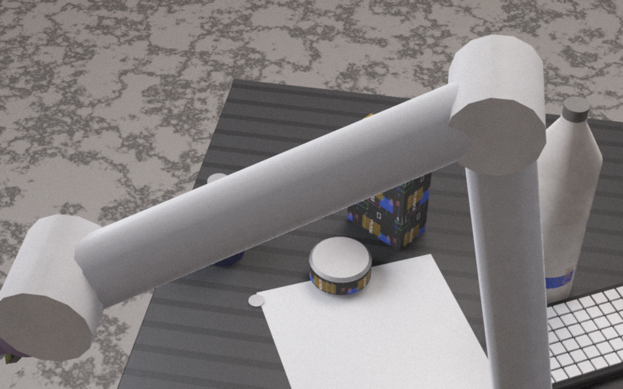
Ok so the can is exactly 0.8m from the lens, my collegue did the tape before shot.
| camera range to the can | 0.8m. |
